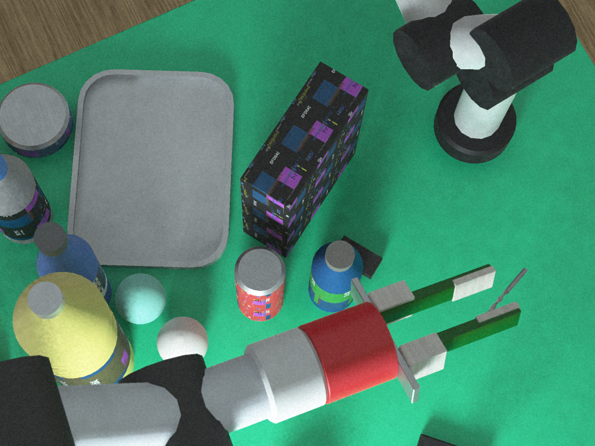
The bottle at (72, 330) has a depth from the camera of 103.8 centimetres.
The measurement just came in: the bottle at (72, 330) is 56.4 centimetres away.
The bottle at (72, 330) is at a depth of 56.4 centimetres.
